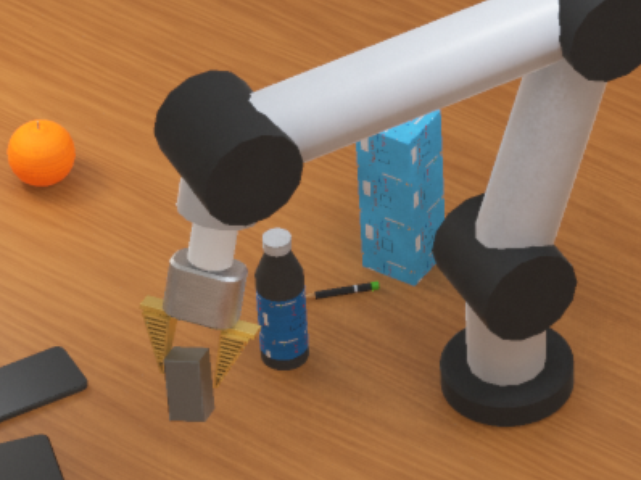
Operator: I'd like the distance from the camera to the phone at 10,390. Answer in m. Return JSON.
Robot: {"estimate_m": 4.71}
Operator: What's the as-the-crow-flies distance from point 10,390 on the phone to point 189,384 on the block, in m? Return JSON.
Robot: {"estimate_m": 0.32}
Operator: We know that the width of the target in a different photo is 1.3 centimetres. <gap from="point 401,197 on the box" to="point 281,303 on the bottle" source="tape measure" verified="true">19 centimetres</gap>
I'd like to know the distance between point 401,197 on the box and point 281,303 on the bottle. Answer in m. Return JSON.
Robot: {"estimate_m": 0.19}
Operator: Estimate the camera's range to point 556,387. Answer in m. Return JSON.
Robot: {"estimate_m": 4.72}
